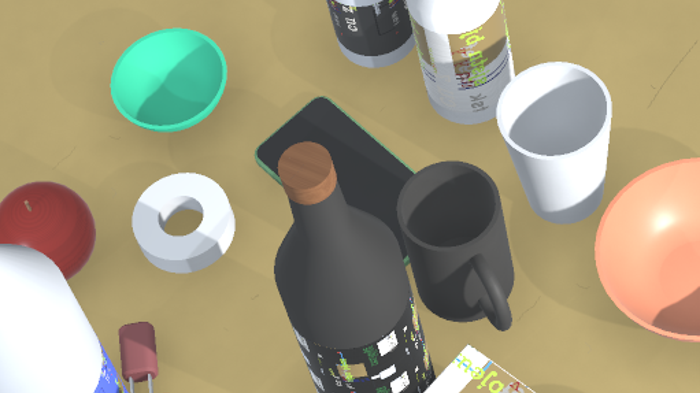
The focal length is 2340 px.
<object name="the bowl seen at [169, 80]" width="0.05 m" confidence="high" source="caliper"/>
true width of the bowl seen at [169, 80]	0.05 m
